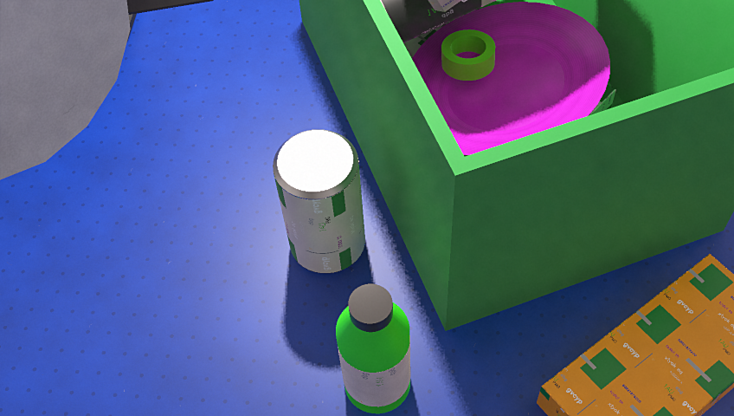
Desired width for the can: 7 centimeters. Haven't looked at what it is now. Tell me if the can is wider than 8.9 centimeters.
Nope.
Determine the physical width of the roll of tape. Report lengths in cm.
Around 4.7 centimeters.
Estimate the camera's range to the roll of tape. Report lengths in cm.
Around 81.3 centimeters.
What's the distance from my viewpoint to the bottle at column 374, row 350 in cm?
Around 62.9 centimeters.
